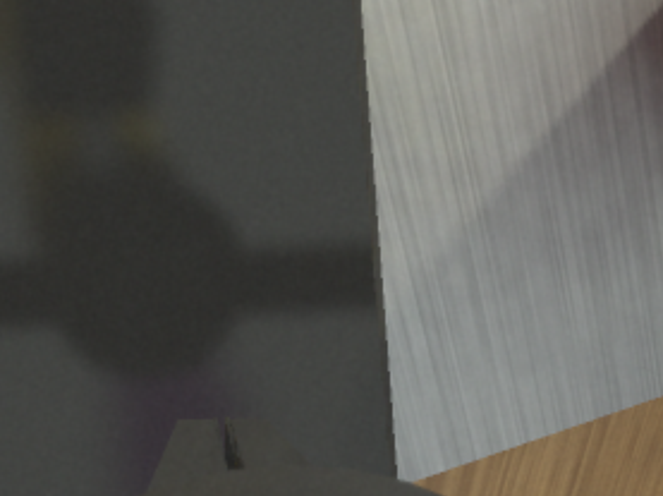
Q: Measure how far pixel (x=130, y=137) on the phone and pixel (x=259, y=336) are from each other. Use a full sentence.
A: The segment joining pixel (x=130, y=137) on the phone and pixel (x=259, y=336) has a length of 4.1 cm.
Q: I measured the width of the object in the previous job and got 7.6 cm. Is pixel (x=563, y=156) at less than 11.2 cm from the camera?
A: No
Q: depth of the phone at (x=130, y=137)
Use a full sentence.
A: The depth at the phone at (x=130, y=137) is 13.4 cm.
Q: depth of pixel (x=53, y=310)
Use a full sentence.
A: Pixel (x=53, y=310) is at a depth of 13.6 cm.
